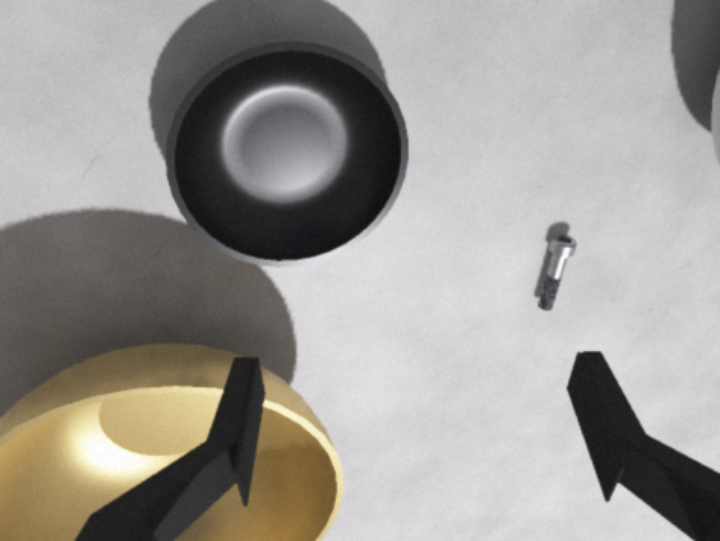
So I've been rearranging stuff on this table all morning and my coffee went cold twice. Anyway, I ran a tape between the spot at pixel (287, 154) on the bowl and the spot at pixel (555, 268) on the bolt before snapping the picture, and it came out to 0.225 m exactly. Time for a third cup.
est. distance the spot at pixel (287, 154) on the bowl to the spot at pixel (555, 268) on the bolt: 0.225 m
